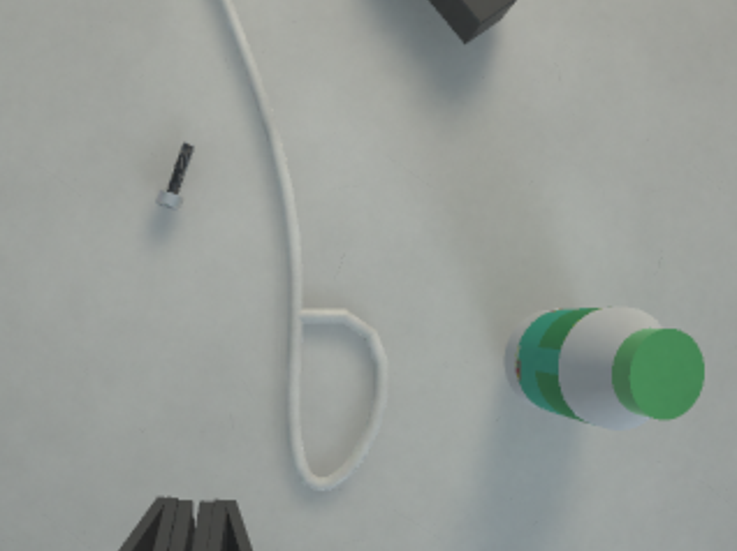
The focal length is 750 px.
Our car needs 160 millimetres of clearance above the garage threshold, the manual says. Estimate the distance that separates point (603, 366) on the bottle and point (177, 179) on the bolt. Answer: It comes to 186 millimetres.
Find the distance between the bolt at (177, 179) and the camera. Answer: Close to 306 millimetres.
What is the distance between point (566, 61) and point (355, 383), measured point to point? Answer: Roughly 183 millimetres.
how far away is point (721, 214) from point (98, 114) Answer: approx 306 millimetres
